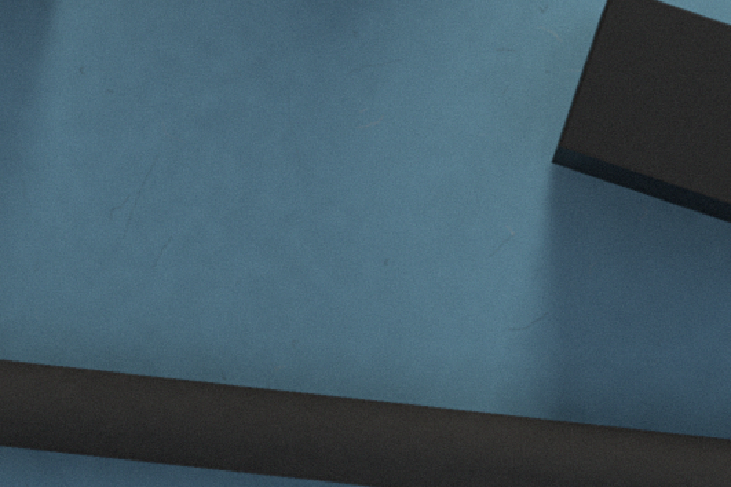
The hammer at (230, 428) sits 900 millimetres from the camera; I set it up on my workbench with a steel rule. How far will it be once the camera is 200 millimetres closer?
700 millimetres

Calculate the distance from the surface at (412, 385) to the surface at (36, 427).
127 millimetres

